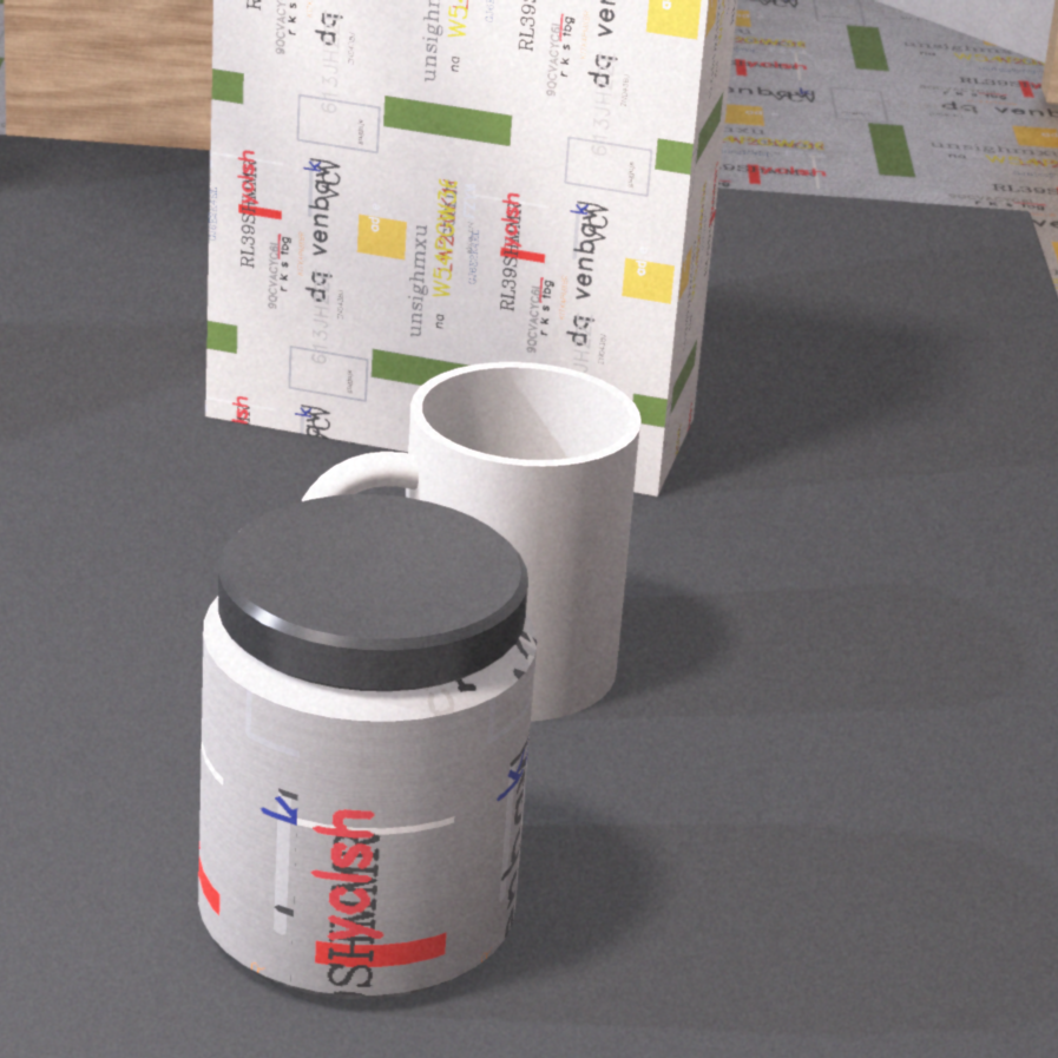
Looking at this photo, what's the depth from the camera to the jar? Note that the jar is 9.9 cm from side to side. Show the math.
True size ≈ 9.9 cm (as stated)
Opposite edges: (202, 743), (528, 749)
Size in pixels = √((528 - 202)² + (749 - 743)²) = 326 px
Focal length ≈ 2970 px
Depth = focal length · true size / size in pixels = 2970 · 9.9 / 326 = 90.2 cm
